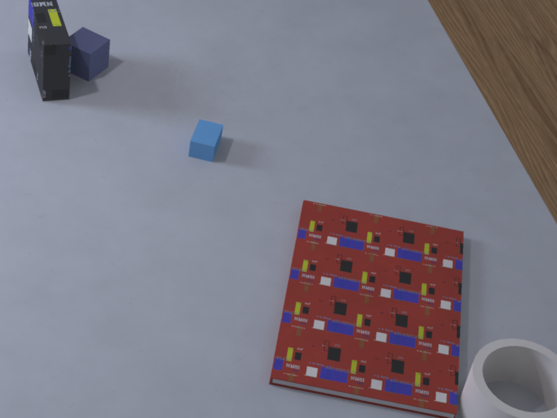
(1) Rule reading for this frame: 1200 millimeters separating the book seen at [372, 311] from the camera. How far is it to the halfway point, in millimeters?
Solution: Going by the figure you gave, it's 600 millimeters.
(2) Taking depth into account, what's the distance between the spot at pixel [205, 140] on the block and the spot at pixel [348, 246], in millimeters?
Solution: A straight line from the spot at pixel [205, 140] on the block to the spot at pixel [348, 246] would be 196 millimeters long.
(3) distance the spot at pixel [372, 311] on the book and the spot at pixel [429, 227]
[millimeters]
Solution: The direct distance between the spot at pixel [372, 311] on the book and the spot at pixel [429, 227] works out to 143 millimeters.
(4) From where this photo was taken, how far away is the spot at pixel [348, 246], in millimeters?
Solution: Relative to the camera, the spot at pixel [348, 246] sits at a depth of 1263 millimeters.
